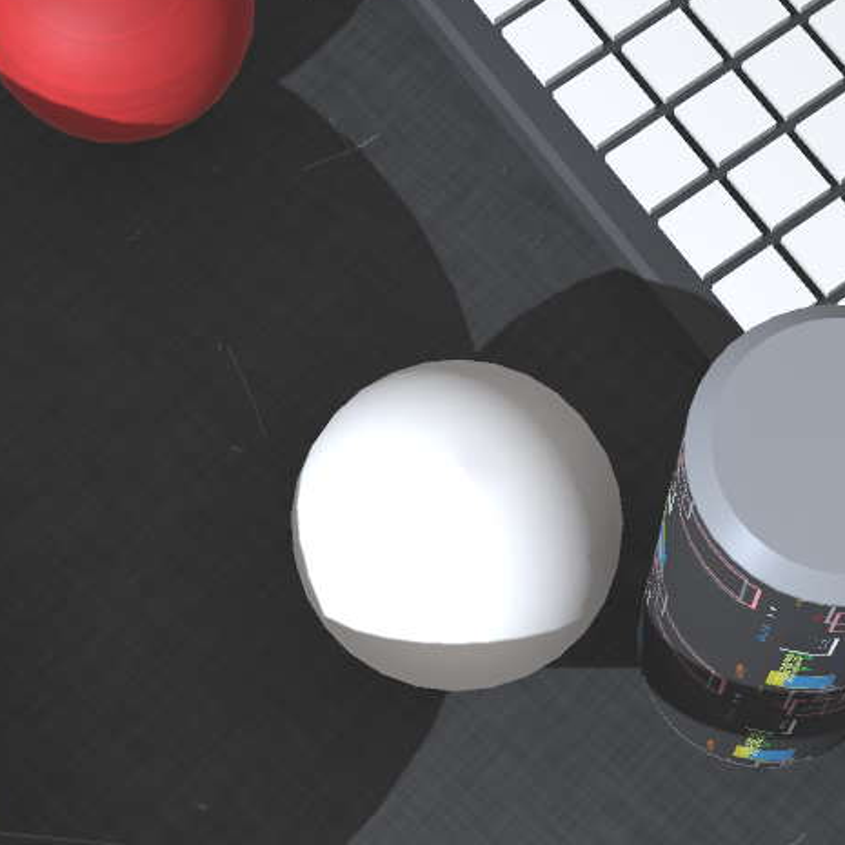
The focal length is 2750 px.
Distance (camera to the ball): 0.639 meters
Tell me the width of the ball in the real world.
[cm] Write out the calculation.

Distance from the camera = 63.9 cm, as given
Edge pixels: (340, 642), (573, 409)
Apparent span = √((573 - 340)² + (642 - 409)²) = 330 px
True span = distance from the camera · apparent span / focal length = 63.9 · 330 / 2750 = 7.7 cm
